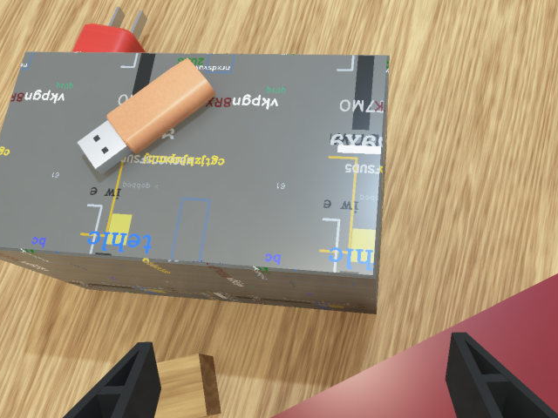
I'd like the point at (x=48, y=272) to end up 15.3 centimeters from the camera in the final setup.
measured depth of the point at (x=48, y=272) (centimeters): 20.1
